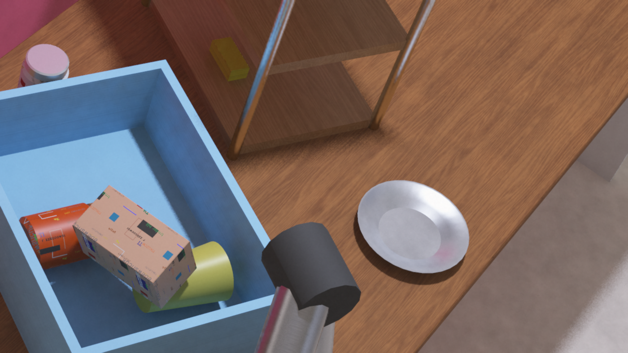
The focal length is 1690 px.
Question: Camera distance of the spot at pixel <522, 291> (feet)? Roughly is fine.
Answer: 11 feet

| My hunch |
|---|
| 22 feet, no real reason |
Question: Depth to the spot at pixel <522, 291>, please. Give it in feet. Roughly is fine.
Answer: 11 feet

